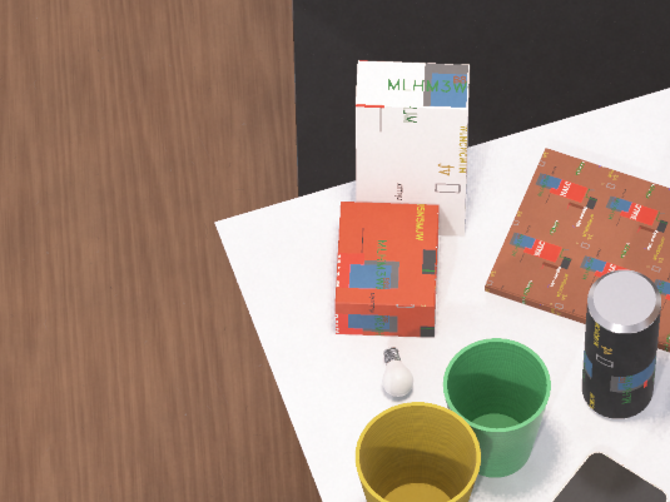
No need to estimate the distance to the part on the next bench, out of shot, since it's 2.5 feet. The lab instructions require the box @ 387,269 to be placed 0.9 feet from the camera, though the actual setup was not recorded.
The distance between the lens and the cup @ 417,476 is 11.9 feet.
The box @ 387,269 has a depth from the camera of 12.1 feet.
